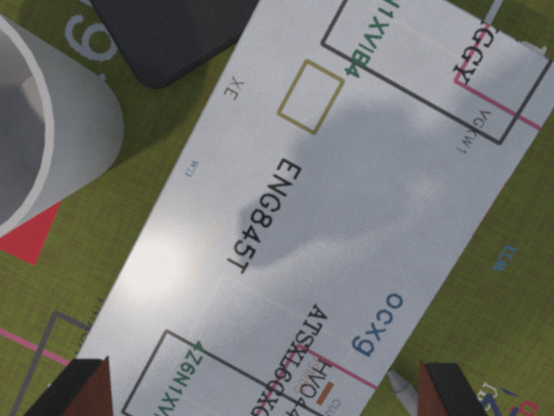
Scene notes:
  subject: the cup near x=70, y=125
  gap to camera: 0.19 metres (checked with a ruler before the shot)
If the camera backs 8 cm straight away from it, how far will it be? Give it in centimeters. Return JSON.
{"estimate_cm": 27}
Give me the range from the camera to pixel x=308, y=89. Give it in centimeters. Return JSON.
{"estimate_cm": 20.8}
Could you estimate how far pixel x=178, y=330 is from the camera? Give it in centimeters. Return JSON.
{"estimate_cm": 22.6}
